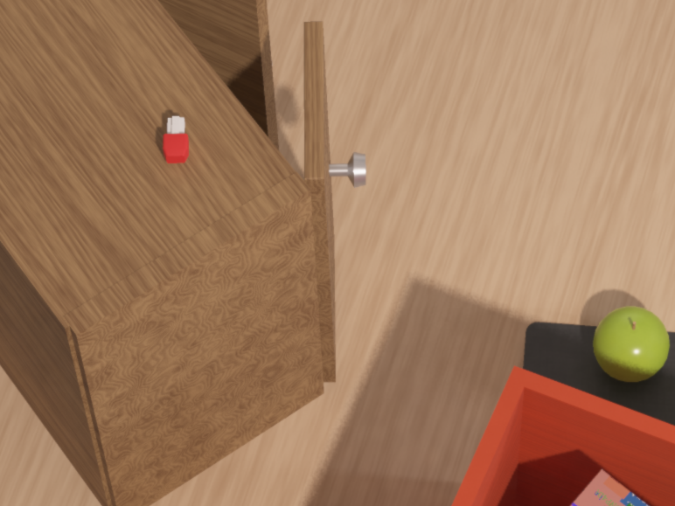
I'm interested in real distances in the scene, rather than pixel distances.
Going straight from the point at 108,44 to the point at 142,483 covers 0.4 metres.
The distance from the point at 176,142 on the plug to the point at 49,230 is 0.1 metres.
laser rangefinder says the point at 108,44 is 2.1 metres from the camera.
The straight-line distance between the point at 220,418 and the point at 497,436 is 0.3 metres.
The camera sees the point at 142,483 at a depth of 2.3 metres.
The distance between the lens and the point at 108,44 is 2.1 metres.
